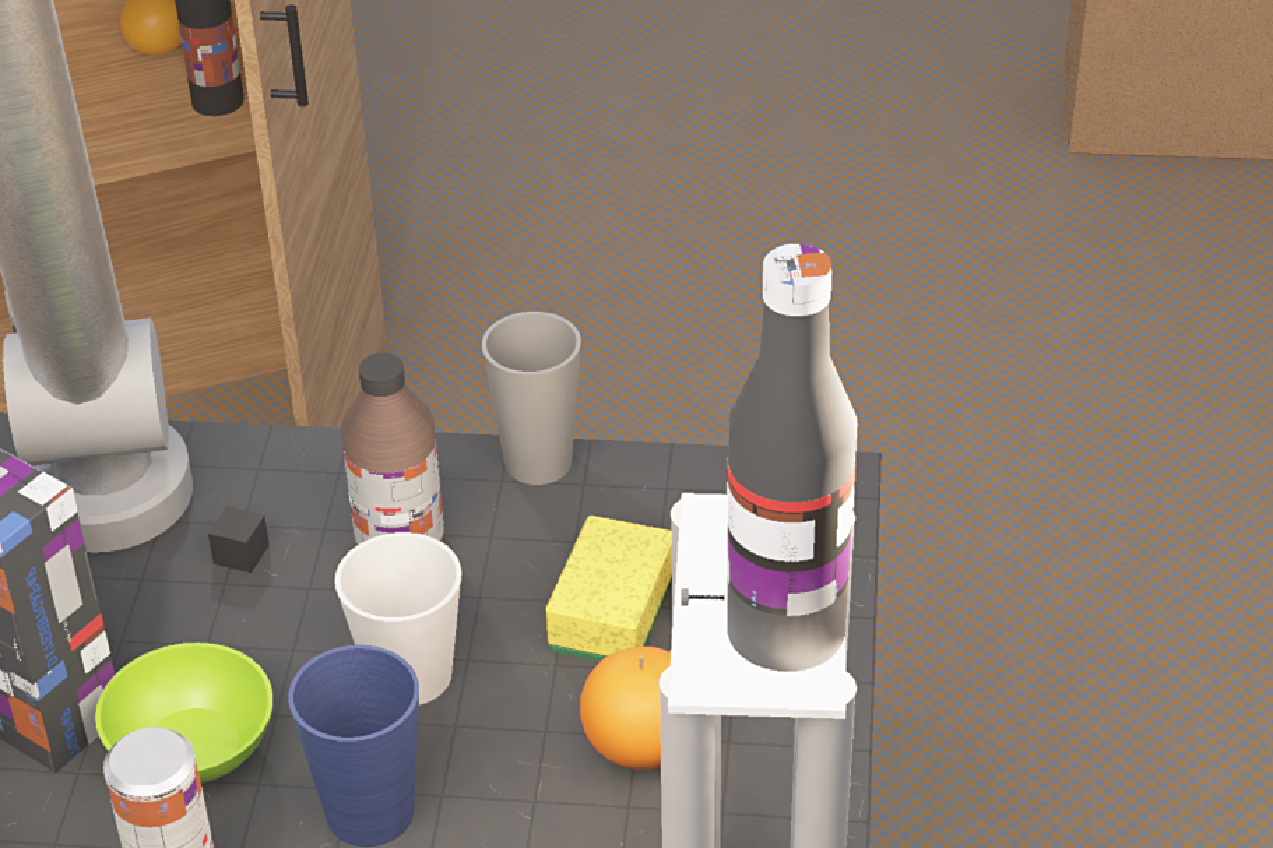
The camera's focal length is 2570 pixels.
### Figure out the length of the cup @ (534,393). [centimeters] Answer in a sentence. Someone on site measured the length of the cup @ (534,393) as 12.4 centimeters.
No need to estimate: it's 12.4 centimeters.

